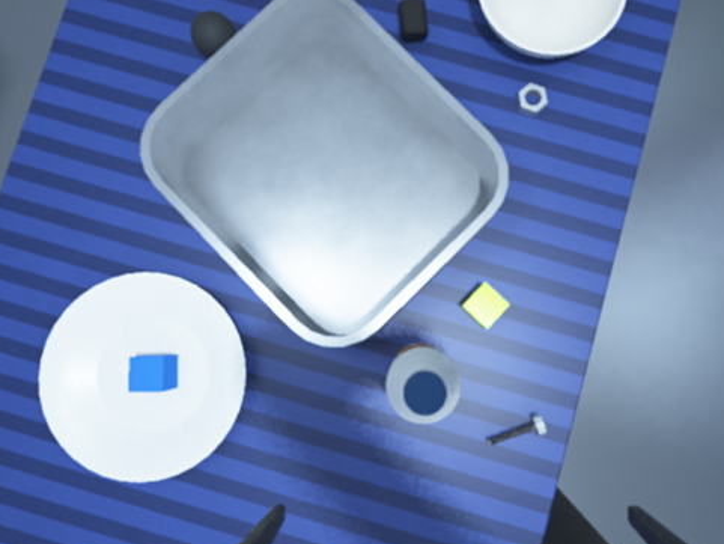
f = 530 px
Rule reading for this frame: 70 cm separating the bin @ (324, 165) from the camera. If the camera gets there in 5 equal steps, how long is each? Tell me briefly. That comes to 14 cm.
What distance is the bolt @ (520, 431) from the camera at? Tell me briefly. 63.3 cm.
